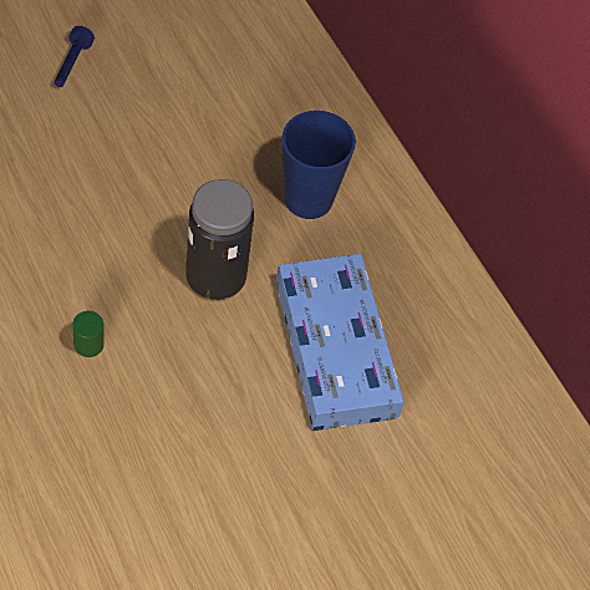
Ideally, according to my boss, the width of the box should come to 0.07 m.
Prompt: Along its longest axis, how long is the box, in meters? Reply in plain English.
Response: The span of the box along its longest direction is 0.18 m.

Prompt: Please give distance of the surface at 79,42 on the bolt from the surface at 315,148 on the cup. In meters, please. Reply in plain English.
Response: In the real scene, the surface at 79,42 on the bolt and the surface at 315,148 on the cup are separated by 0.32 m, point to point.

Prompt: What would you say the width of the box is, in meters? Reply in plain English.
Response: The width across the box works out to 0.09 m.

